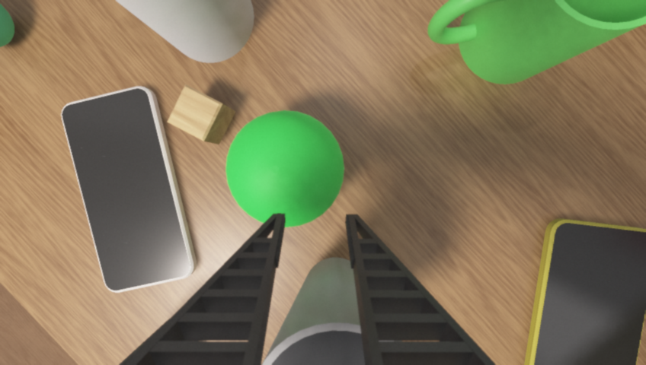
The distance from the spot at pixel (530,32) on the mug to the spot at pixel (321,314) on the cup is 17.7 centimetres.
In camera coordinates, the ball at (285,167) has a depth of 14.4 centimetres.
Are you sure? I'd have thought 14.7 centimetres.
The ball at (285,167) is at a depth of 14.4 centimetres.
